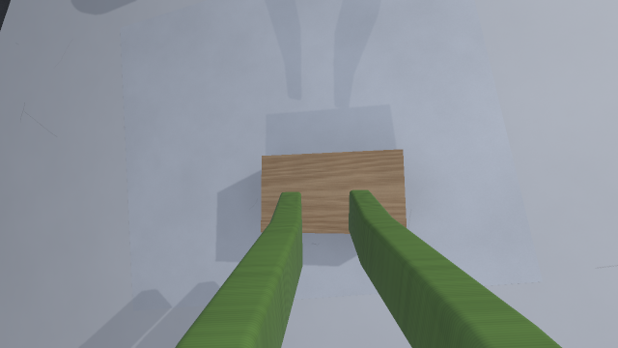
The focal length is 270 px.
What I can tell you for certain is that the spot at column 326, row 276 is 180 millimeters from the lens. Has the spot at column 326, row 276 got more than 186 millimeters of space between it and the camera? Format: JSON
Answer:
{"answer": false}
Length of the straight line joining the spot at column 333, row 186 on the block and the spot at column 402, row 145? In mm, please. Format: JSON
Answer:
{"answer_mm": 58}
